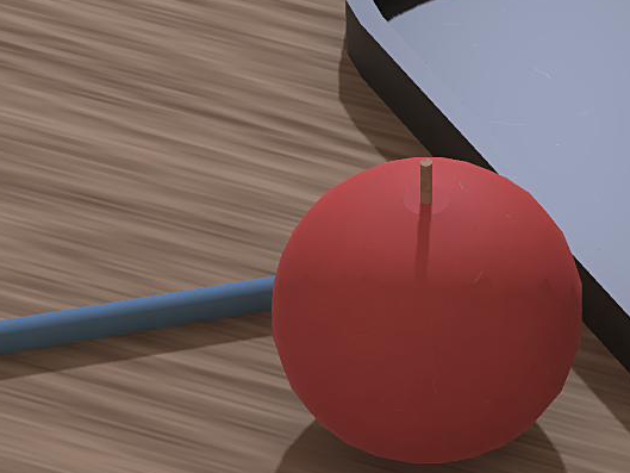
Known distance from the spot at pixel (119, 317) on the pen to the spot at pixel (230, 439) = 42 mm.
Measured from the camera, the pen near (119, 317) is 1015 mm away.
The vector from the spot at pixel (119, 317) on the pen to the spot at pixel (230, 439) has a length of 42 mm.
